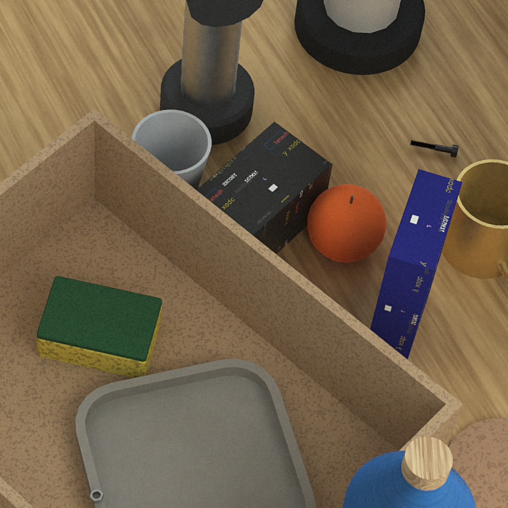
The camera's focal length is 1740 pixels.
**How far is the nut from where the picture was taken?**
Looks like 4.6 ft.

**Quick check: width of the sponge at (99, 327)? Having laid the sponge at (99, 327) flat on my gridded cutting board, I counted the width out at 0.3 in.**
Roughly 0.3 ft. The 0.3 in figure must have the wrong number or unit.

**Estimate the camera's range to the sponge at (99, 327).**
It's 4.8 ft away.

